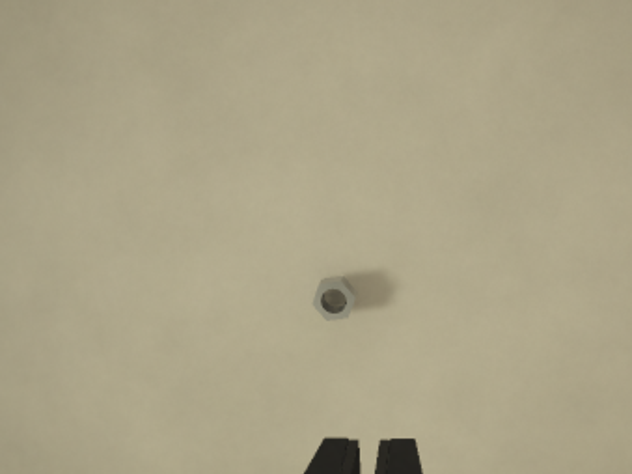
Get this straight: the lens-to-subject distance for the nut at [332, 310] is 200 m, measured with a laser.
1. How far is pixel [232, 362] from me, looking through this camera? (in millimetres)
~210 mm.
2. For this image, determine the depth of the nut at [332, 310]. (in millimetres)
200 m can't be right. It looks like about 195 mm.
